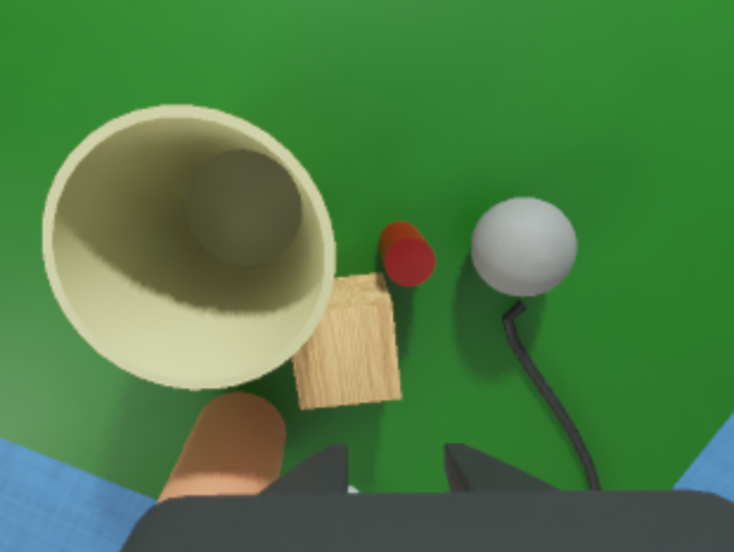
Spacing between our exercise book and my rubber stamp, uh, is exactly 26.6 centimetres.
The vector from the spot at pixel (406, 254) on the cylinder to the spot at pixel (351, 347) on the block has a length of 4.4 centimetres.
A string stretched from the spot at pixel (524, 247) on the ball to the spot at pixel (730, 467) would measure 19.8 centimetres.
